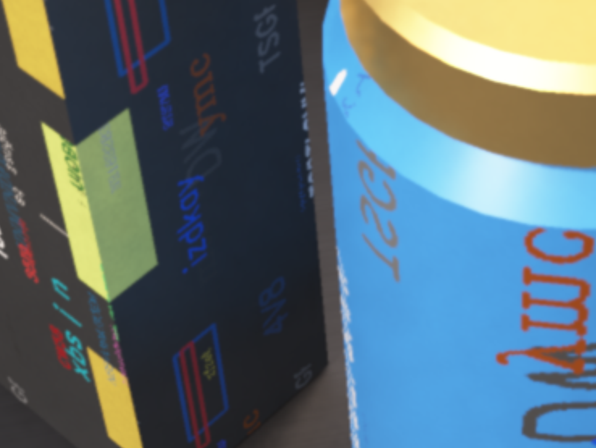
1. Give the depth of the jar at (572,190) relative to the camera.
About 20 cm.
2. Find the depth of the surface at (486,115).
Somewhere near 20 cm.
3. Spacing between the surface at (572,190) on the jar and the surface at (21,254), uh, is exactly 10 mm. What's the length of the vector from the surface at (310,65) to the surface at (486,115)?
My estimate is 17 cm.
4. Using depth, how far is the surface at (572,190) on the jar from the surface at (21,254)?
It looks closer to 10 cm, so I'd double-check that 10 mm.
